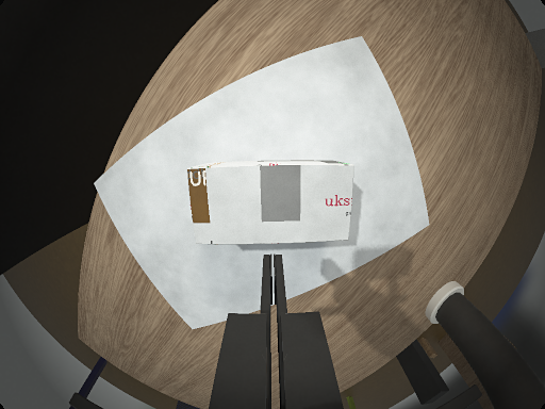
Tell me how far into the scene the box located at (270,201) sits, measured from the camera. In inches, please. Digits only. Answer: 6.2
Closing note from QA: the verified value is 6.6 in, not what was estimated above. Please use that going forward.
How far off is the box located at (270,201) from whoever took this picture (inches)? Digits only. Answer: 6.6
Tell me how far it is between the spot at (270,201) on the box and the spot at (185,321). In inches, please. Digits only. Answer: 10.3
